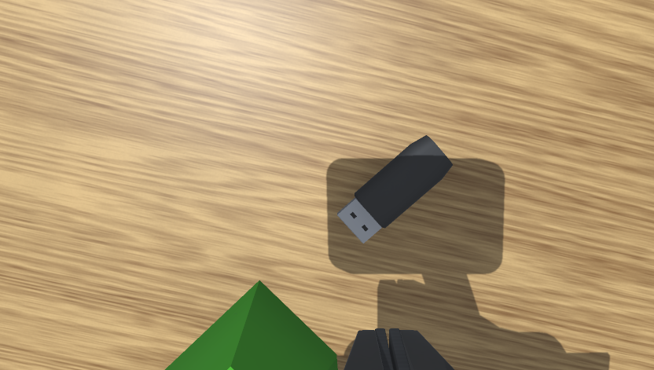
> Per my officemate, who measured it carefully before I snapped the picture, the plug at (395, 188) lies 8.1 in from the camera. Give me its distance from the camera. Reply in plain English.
The depth of the plug at (395, 188) is 8.1 in.
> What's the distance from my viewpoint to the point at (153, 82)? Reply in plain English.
The point at (153, 82) sits 8.2 in from the camera.
